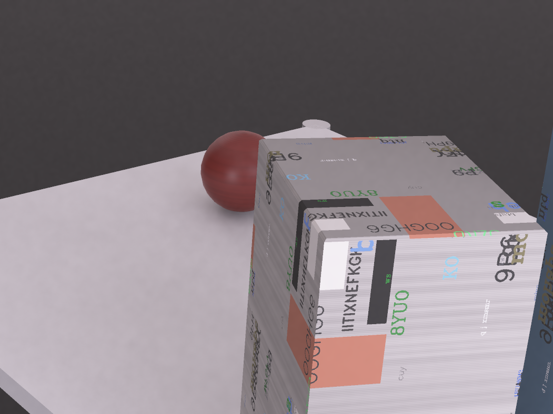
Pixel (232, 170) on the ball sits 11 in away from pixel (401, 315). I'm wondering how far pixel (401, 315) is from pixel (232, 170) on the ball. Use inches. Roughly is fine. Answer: 11
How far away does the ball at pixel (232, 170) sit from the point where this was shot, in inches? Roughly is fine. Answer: 24
